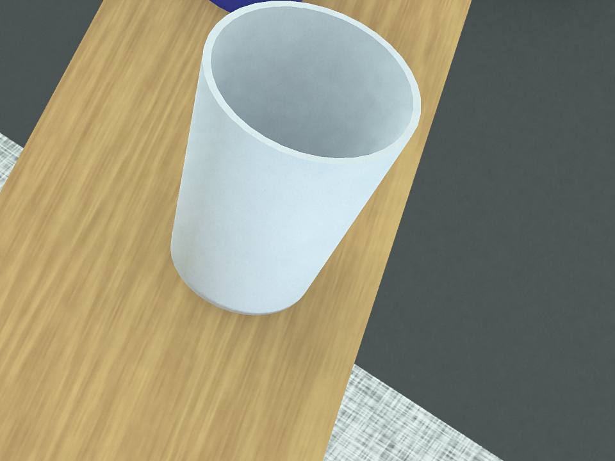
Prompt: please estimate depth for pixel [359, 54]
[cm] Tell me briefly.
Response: About 76.9 cm from the camera.

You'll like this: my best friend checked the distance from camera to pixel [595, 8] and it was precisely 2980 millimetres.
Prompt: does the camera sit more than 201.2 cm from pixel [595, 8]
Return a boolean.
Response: True

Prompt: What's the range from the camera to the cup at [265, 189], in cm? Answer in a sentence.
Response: It's 69.1 cm away.

